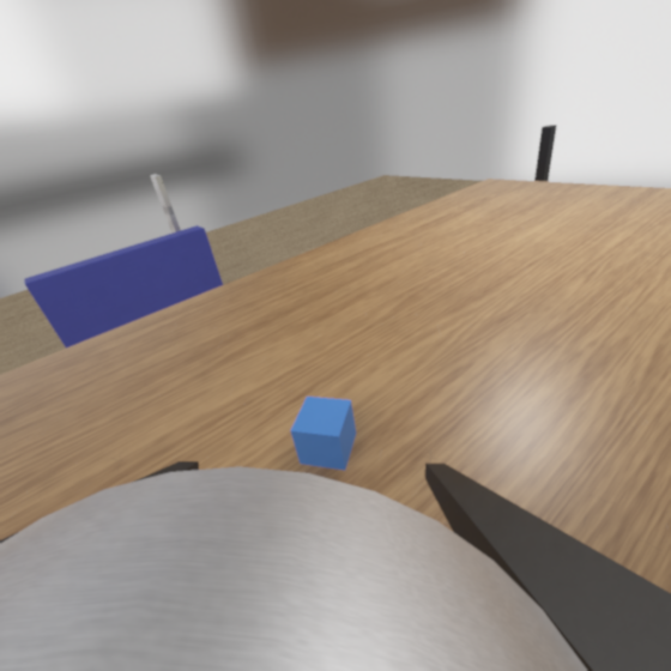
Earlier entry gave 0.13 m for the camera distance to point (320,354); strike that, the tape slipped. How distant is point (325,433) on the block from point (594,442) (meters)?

I'd say 0.174 m.

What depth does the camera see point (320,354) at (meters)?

Close to 0.367 m.

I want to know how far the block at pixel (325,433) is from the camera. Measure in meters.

Roughly 0.235 m from the viewpoint.

